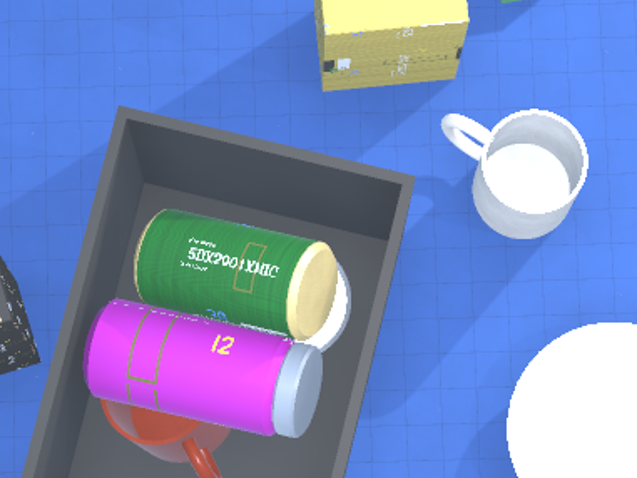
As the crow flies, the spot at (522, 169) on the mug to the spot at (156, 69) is 0.28 metres.
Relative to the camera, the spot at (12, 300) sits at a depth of 1.88 metres.
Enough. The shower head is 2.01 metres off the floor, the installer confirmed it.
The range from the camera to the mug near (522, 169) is 2.03 metres.
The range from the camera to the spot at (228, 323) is 1.82 metres.
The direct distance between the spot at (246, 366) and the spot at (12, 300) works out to 0.19 metres.
